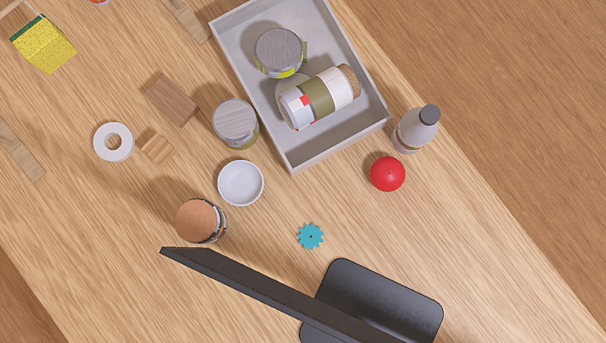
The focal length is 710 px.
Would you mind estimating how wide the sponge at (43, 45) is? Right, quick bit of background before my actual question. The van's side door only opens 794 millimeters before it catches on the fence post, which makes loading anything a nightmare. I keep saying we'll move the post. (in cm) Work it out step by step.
Distance ≈ 98.9 cm
Endpoints: (26, 59), (61, 31)
Size in pixels = √((61 - 26)² + (59 - 31)²) = 45 px
Physical size = distance · size in pixels / focal length = 98.9 · 45 / 710 = 6.3 cm
